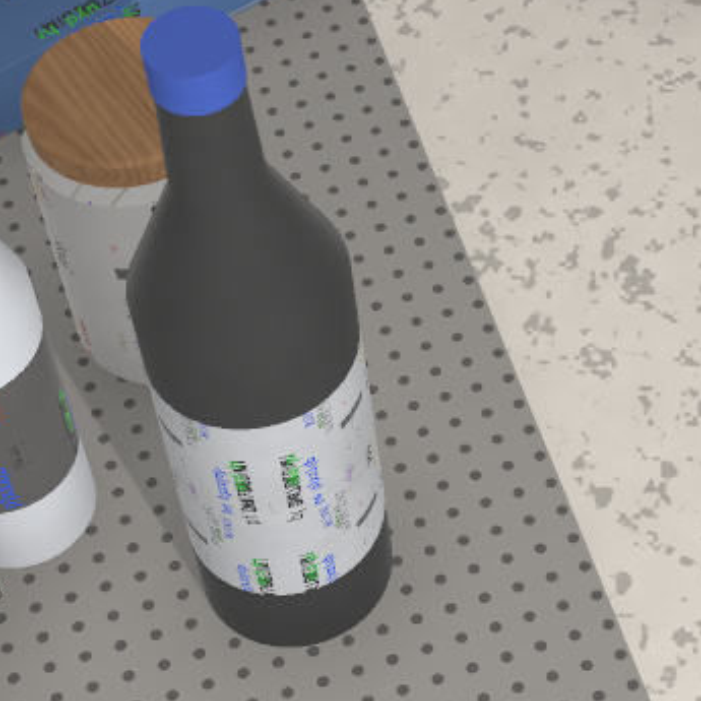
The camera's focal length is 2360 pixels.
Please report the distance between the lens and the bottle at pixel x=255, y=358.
773 mm
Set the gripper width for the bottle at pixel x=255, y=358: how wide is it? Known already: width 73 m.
That 73 m doesn't fit this picture. I'd estimate 73 mm.
